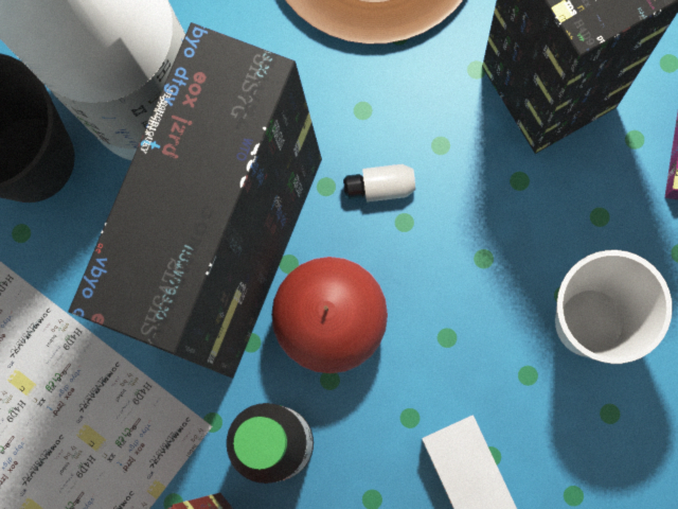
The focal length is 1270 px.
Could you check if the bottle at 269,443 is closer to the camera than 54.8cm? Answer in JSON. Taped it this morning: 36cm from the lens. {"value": true}
